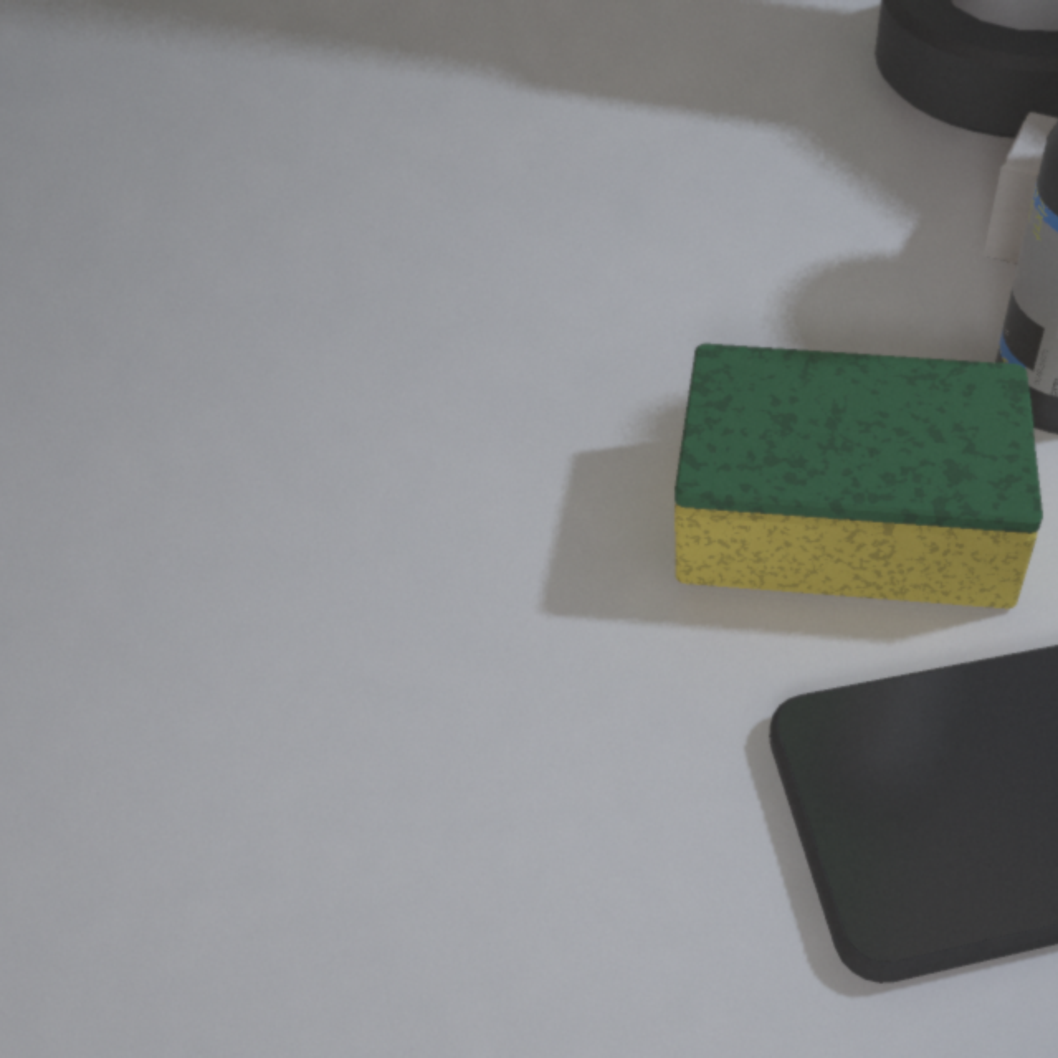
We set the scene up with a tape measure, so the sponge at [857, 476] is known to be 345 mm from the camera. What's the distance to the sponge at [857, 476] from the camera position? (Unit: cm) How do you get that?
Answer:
Depth = 34.5 cm, as given
So the depth is 34.5 cm.
